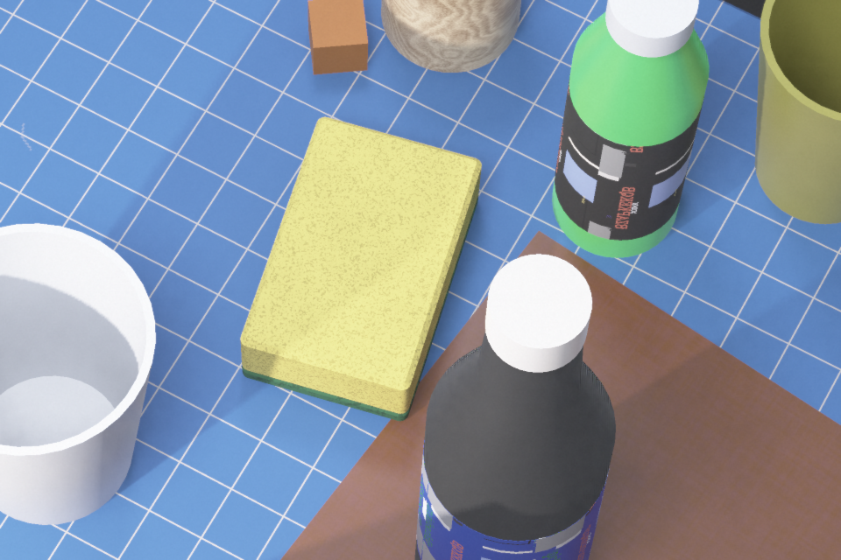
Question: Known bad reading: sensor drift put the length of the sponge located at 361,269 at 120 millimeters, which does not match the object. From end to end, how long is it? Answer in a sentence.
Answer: My estimate is 100 millimeters.

